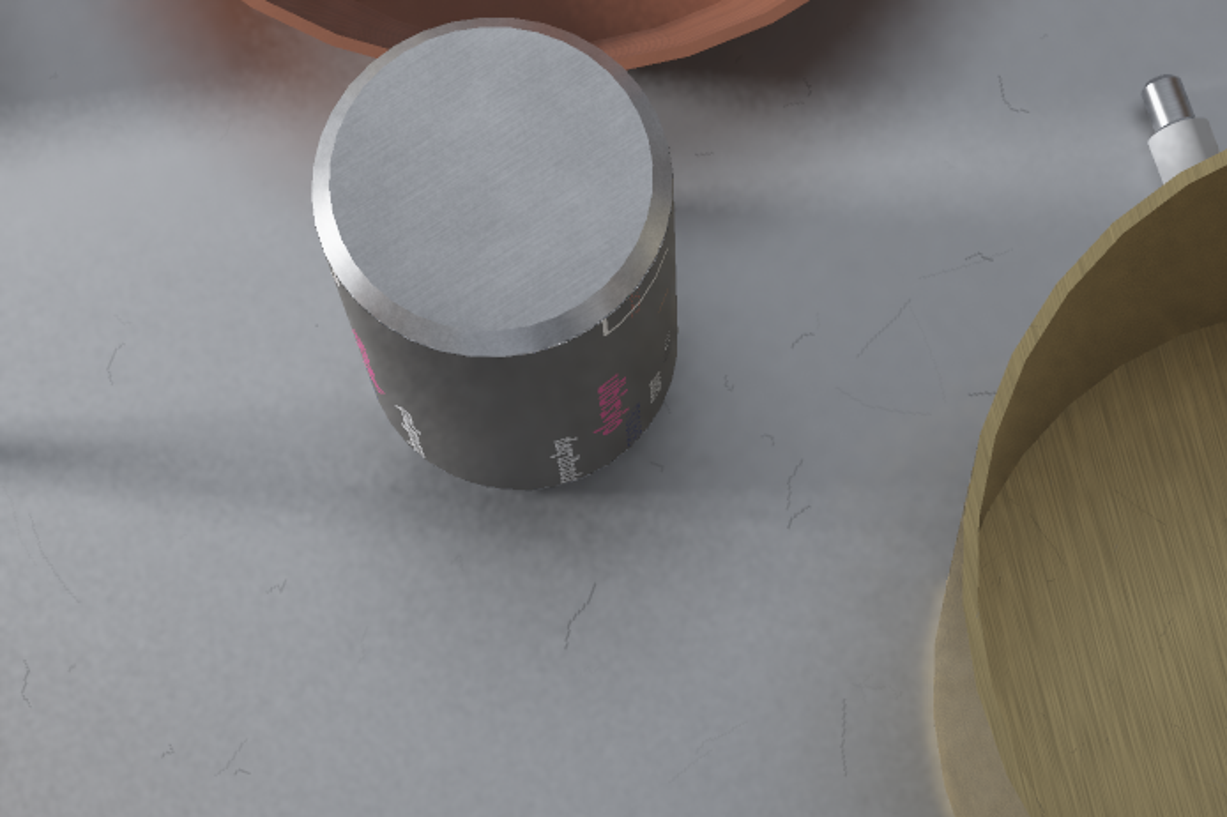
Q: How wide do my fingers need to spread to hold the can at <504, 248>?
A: I'd put it at 0.07 m.
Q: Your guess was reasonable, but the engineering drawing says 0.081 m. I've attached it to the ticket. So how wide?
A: 0.081 m wide.
